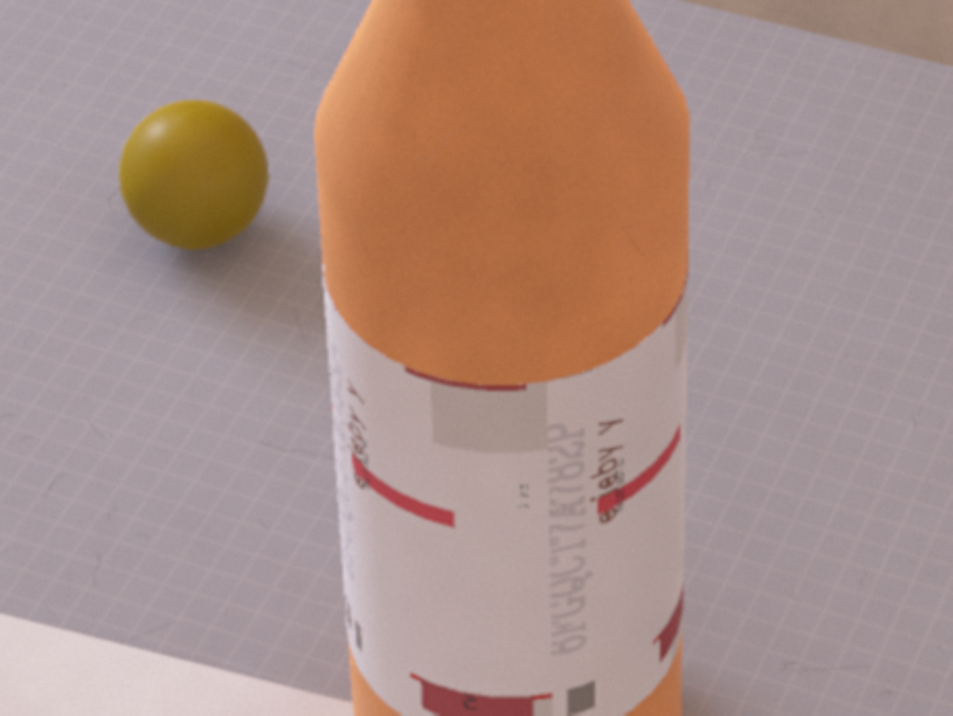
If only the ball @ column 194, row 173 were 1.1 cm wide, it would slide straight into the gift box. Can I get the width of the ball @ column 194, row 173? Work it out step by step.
Depth ≈ 99.6 cm
Edges: (119, 174), (267, 174)
Apparent size = 267 - 119 = 148 px
Focal length ≈ 3790 px
True size = depth · apparent size / focal length = 99.6 · 148 / 3790 = 3.9 cm
